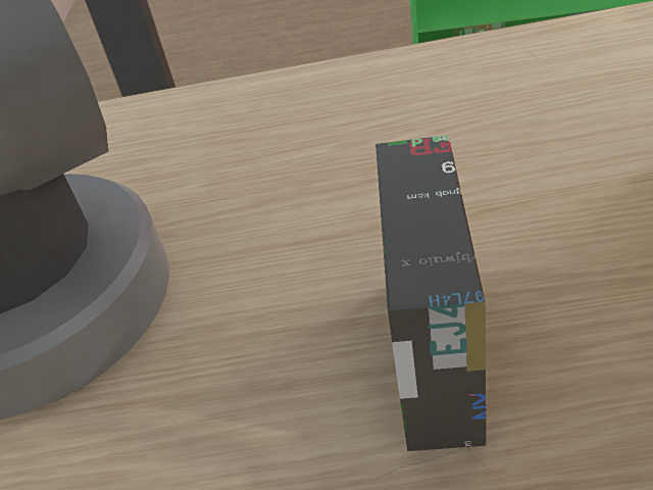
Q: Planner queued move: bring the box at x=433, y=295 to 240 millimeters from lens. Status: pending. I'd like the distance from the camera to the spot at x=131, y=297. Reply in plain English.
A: Its depth is about 298 millimeters.
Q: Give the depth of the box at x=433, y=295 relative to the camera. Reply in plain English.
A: The depth is 202 millimeters.
